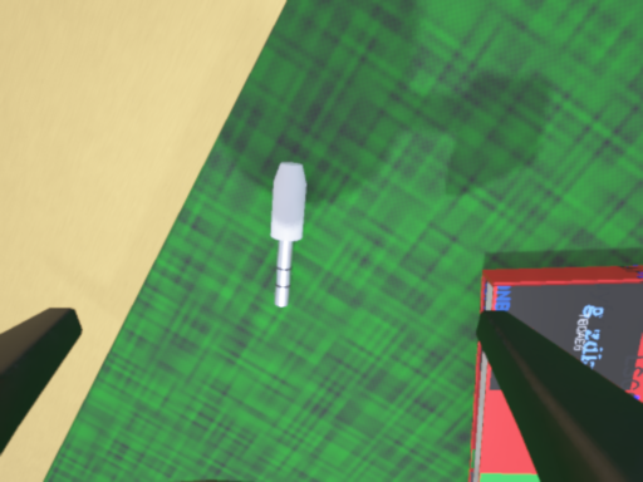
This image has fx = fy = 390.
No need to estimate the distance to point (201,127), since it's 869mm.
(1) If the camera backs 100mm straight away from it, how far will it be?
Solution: Going by the figure you gave, it's 969mm.
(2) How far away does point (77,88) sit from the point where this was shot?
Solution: The camera is separated from point (77,88) by 865mm.
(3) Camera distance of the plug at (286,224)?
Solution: The camera is separated from the plug at (286,224) by 154mm.
